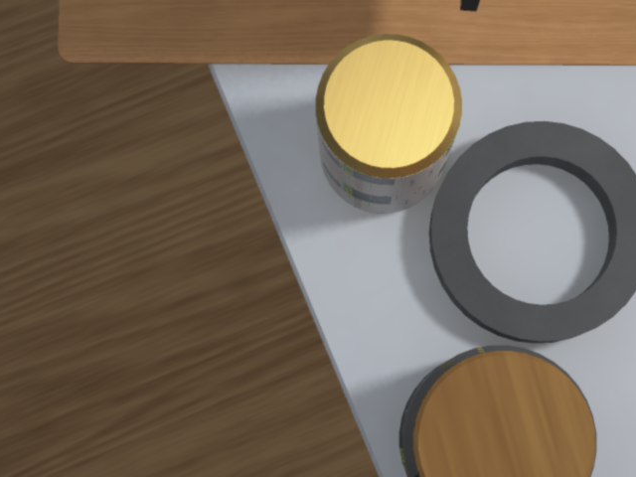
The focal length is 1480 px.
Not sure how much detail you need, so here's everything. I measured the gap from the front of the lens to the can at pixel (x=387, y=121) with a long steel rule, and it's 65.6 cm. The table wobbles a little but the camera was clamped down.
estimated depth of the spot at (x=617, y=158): 75.1 cm
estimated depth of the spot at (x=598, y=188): 75.7 cm
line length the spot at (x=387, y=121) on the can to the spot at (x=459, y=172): 10.6 cm
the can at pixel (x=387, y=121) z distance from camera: 65.6 cm
